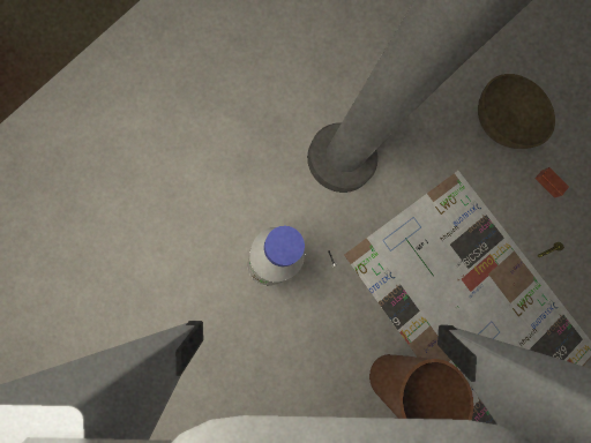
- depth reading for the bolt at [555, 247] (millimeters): 459
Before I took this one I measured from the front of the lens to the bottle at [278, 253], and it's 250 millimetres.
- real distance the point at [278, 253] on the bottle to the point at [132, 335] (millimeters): 217
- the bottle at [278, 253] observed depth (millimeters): 250
